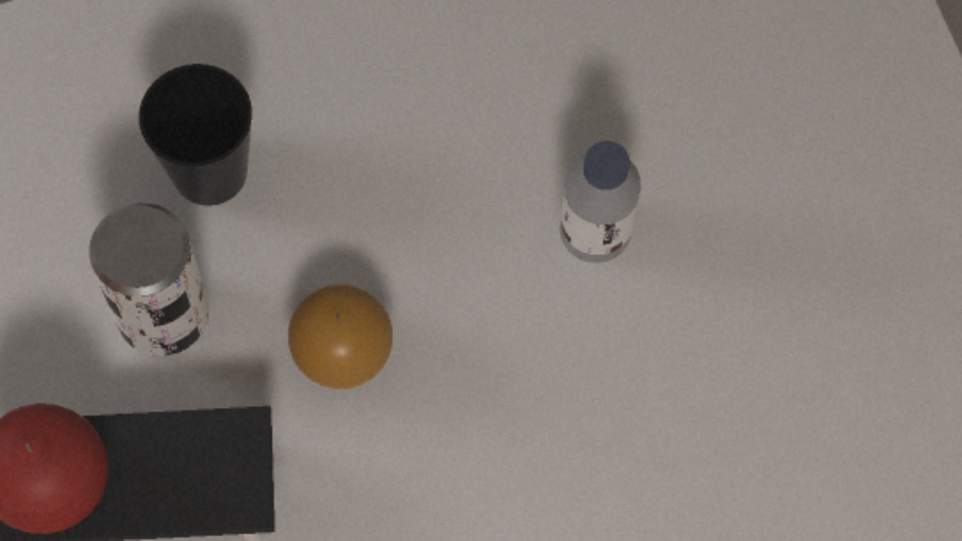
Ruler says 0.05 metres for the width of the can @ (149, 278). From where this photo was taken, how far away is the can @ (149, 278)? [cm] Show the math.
True span = 5.0 cm, as given
Edges: (105, 294), (196, 264)
Span in pixels = sqrt((196 - 105)^2 + (294 - 264)^2) = 96 px
Focal length: about 2050 px
Depth = focal length * true span / span in pixels = 2050 * 5.0 / 96 = 106.8 cm
